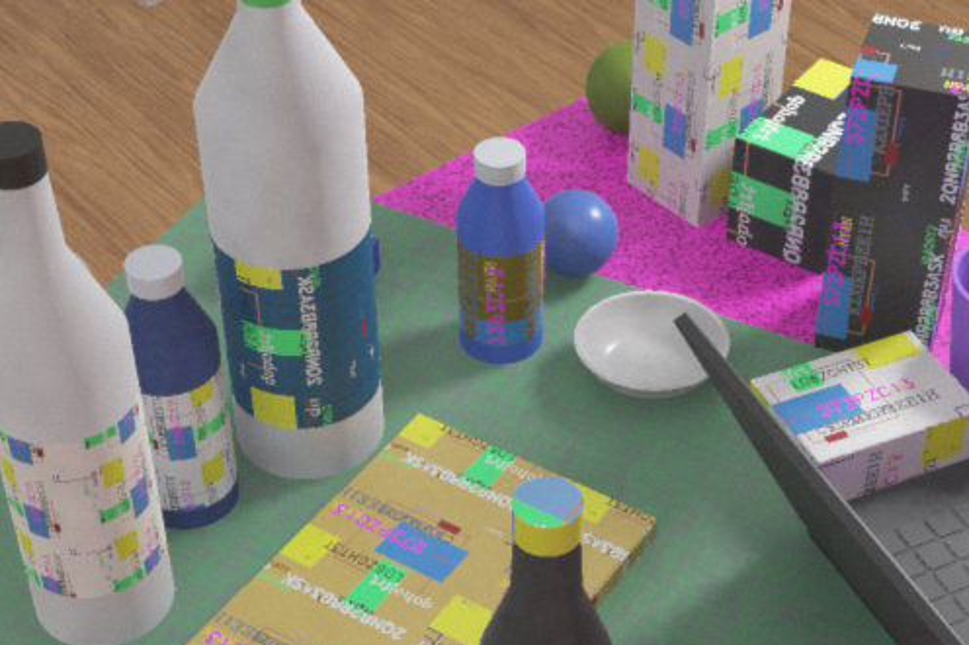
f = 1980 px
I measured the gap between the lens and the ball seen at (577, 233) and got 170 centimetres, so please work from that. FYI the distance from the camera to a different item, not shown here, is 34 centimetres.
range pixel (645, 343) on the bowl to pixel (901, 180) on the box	26.3 centimetres.
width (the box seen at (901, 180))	10 centimetres.
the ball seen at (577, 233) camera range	170 centimetres.
